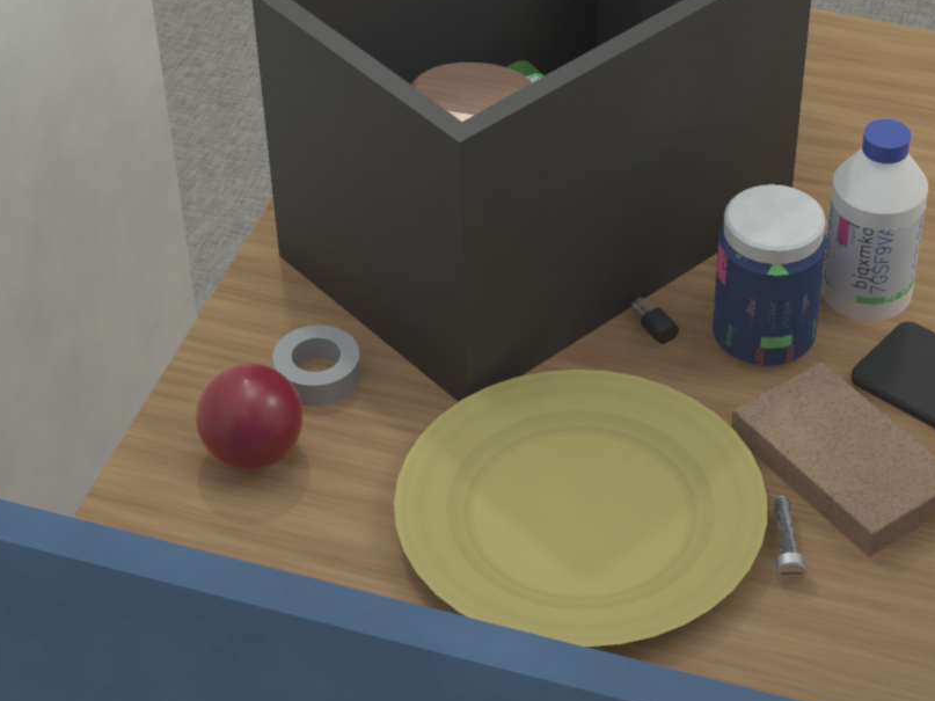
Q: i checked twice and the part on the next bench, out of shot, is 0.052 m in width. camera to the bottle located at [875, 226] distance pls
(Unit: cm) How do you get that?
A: Actual size ≈ 6.0 cm
Edge pixels: (830, 214), (922, 225)
Apparent size = sqrt((922 - 830)^2 + (225 - 214)^2) = 93 px
Focal length ≈ 2310 px
Distance = focal length * actual size / apparent size = 2310 * 6.0 / 93 = 149.0 cm
